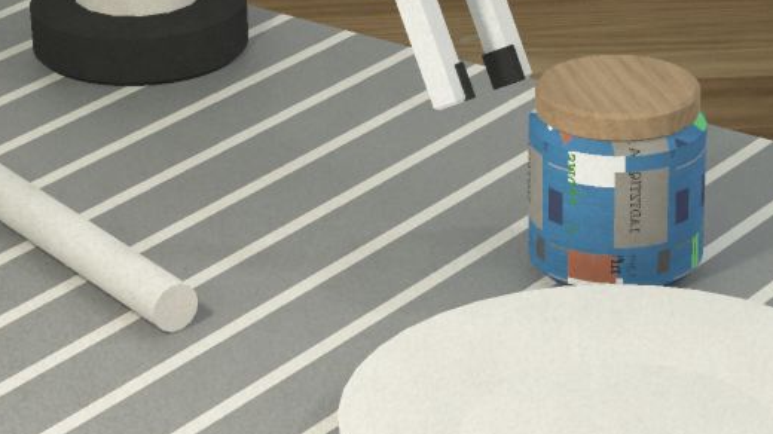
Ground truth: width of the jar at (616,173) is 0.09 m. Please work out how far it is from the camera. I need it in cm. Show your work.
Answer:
True size: about 9.0 cm (from the question)
Edge pixels: (528, 170), (705, 170)
Apparent size = 705 - 528 = 177 px
Focal length: about 2900 px
Depth = focal length * true size / apparent size = 2900 * 9.0 / 177 = 147.5 cm
